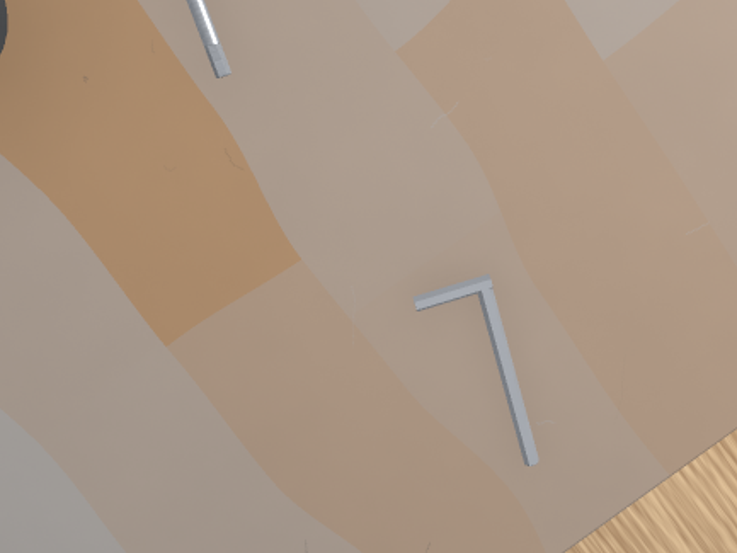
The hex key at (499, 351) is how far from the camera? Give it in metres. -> 0.314 m
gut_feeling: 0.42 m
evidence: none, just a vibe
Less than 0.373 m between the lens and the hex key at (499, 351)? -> Yep
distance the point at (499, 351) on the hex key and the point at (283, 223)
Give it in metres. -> 0.087 m
